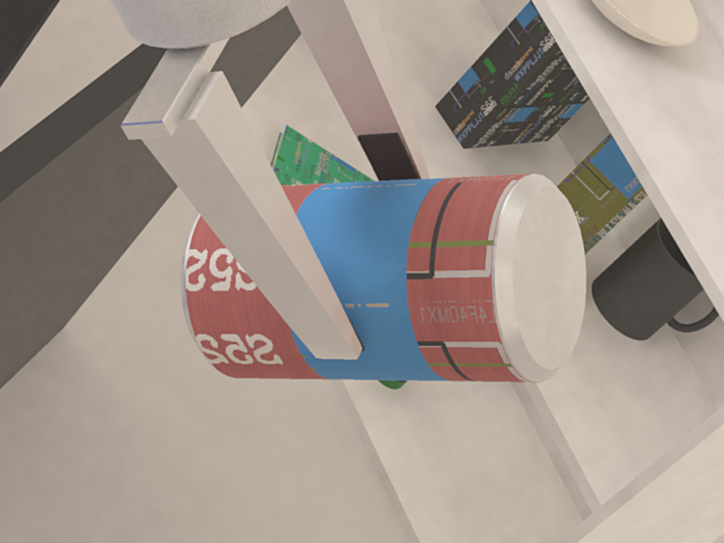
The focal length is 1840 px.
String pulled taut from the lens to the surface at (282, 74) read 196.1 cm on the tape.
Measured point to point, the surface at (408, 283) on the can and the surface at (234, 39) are 55.6 cm apart.
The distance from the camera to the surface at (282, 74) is 196.1 cm.
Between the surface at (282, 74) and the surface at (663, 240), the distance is 49.4 cm.
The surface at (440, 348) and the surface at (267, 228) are 6 cm apart.
